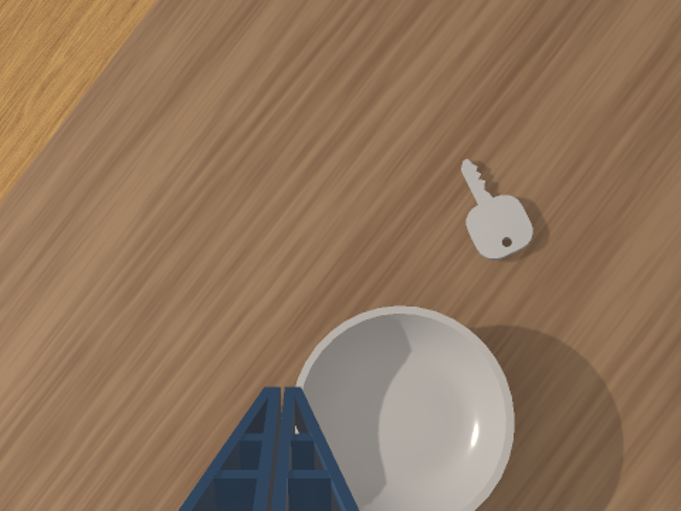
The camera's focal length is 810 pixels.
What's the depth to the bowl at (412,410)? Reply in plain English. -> The depth is 318 millimeters.
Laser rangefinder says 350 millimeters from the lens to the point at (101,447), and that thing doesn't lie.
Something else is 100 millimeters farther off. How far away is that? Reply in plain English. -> It works out to 450 millimeters.
